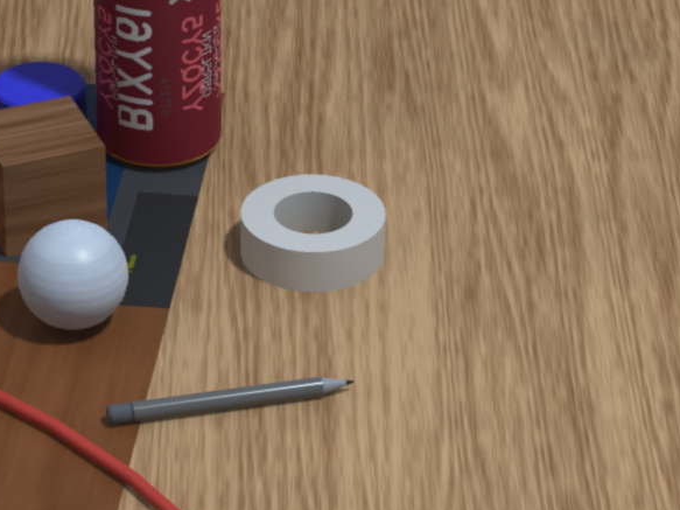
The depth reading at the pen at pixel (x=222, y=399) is 1.178 m.
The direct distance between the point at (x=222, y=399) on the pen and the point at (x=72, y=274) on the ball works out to 0.077 m.
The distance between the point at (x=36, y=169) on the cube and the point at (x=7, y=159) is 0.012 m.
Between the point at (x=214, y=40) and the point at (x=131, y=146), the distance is 0.056 m.
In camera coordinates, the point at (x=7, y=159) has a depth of 1.215 m.
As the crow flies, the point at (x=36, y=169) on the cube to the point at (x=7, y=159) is 0.012 m.
